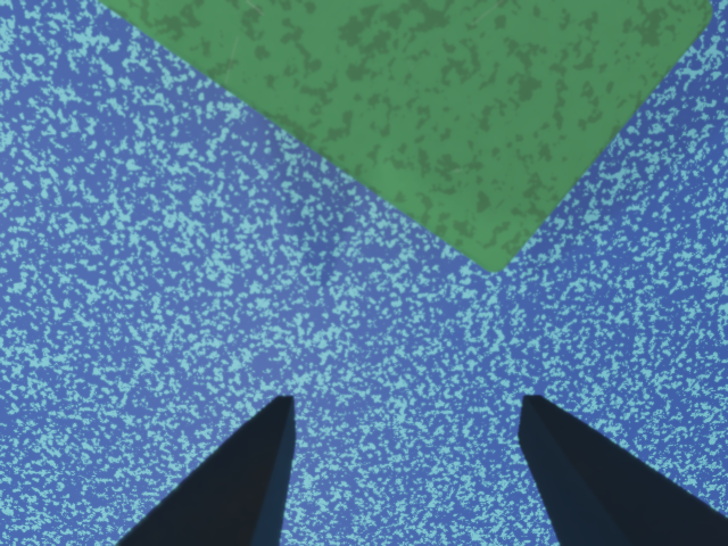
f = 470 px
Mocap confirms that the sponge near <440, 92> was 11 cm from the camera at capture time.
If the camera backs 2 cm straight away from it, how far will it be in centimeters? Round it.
Going by the figure you gave, it's 13 cm.
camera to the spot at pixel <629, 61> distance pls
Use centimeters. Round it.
The spot at pixel <629, 61> is at a depth of 11 cm.
